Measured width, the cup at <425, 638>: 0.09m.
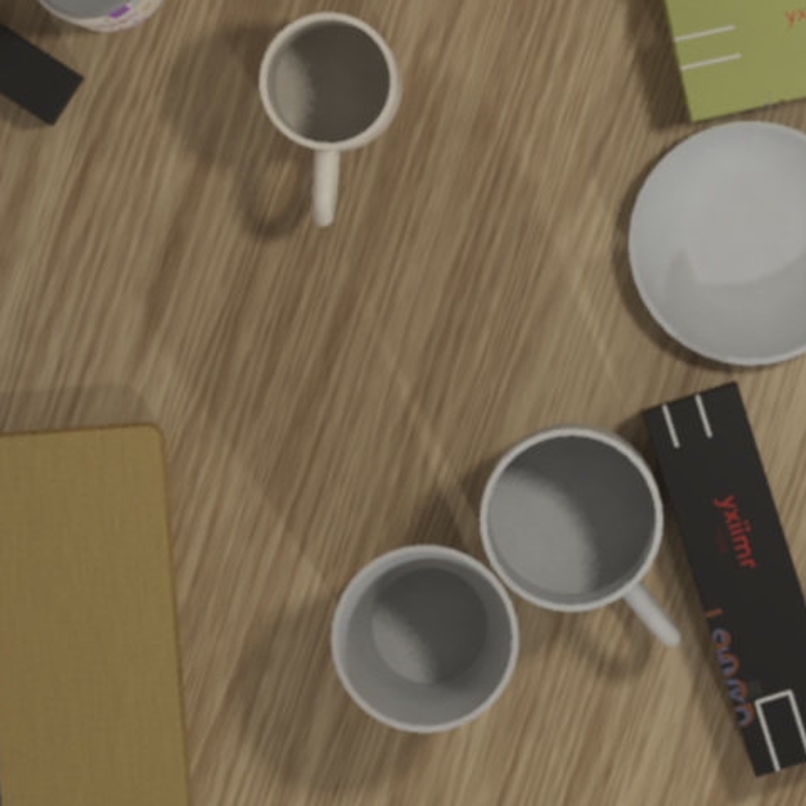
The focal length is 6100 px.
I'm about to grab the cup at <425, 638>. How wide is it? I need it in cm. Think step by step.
Physical size ≈ 9.0 cm (as stated)
There's nothing to calculate: the width is 9.0 cm.
